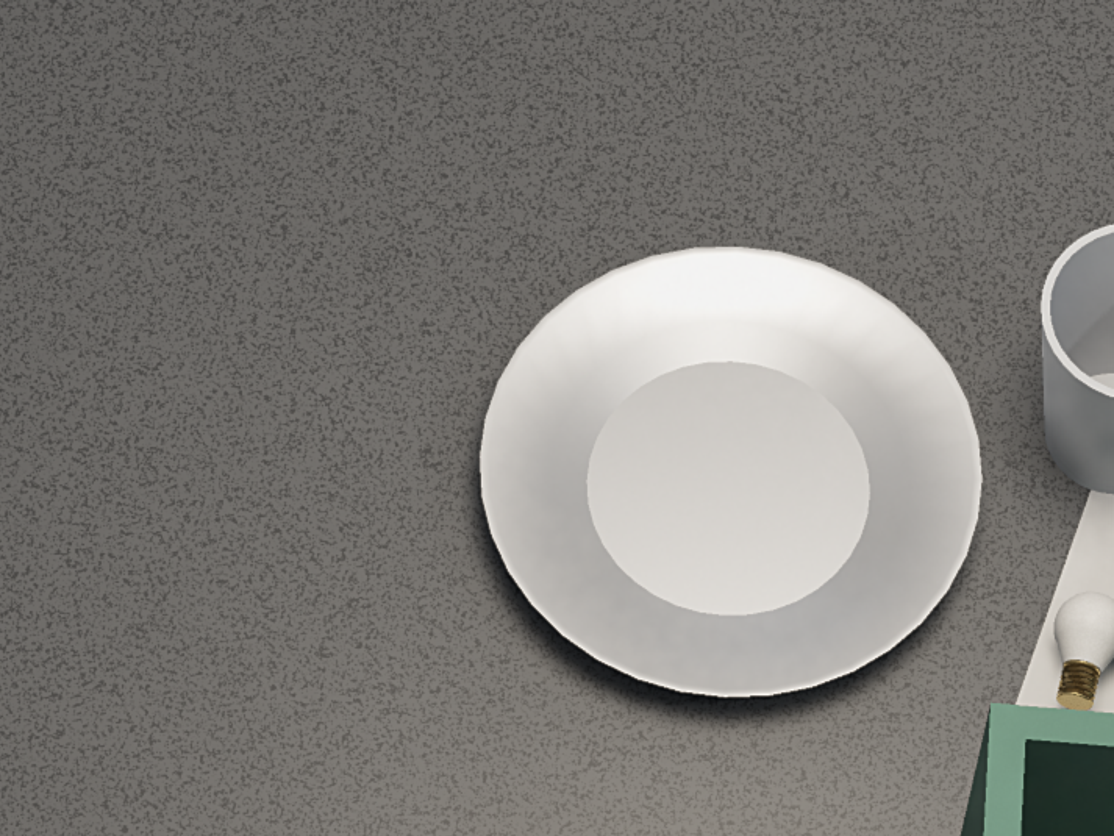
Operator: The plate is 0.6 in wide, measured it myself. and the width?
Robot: Roughly 0.6 feet. The 0.6 in figure must have the wrong number or unit.
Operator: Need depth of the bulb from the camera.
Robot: 7.4 feet
